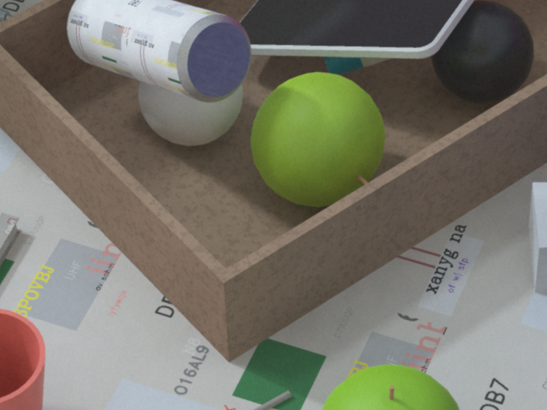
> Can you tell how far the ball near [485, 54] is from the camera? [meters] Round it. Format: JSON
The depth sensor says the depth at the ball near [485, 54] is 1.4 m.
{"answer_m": 1.4}
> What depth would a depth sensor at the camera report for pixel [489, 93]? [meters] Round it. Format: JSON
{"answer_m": 1.4}
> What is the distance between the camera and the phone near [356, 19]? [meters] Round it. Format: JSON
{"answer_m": 1.4}
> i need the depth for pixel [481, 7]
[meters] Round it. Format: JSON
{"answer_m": 1.4}
